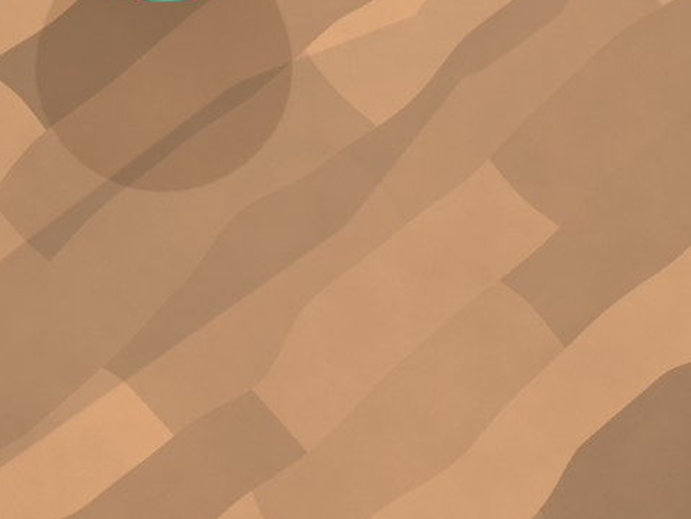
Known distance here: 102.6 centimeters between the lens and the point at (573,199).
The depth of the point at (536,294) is 101.8 centimeters.
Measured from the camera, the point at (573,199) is 102.6 centimeters away.
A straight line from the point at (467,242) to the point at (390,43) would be 8 centimeters long.
